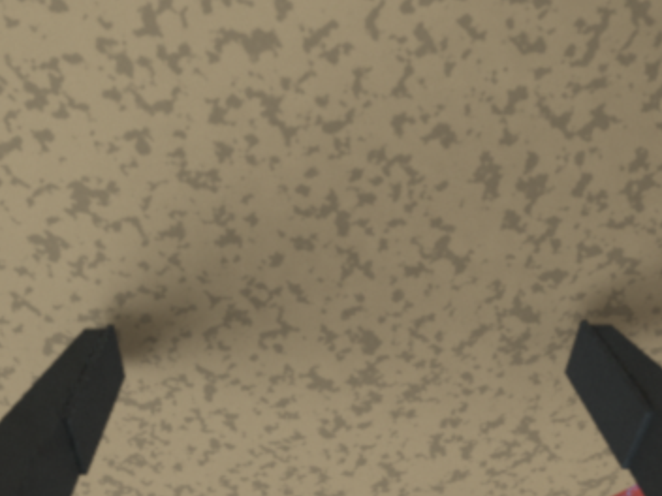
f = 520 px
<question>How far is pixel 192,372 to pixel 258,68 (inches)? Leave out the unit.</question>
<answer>3</answer>
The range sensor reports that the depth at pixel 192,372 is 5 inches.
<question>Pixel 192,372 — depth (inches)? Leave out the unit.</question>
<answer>5</answer>
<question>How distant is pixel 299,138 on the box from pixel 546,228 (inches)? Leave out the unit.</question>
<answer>2.2</answer>
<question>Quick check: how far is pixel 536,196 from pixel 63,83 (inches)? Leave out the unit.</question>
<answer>3.7</answer>
